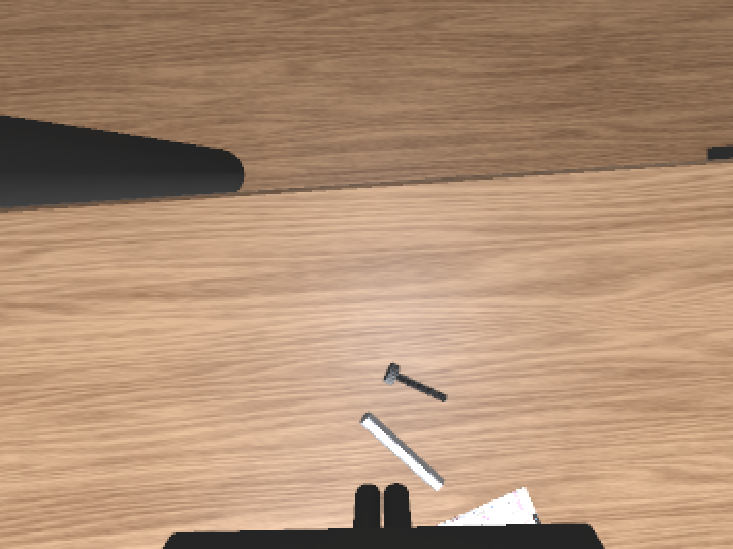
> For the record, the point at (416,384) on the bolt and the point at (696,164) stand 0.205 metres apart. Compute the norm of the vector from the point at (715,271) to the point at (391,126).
0.773 metres
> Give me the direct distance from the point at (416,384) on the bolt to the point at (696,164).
0.205 metres
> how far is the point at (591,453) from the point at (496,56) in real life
0.841 metres
